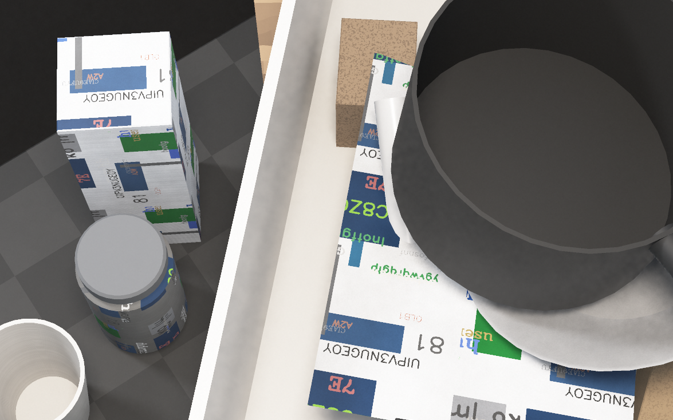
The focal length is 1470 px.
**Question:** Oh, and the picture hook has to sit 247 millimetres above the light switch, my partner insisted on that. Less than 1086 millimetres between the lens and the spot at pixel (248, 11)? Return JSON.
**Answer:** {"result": false}

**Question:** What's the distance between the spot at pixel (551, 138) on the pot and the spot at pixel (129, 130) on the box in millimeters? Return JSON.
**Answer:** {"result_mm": 285}

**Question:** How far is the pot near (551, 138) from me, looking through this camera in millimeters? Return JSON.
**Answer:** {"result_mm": 997}

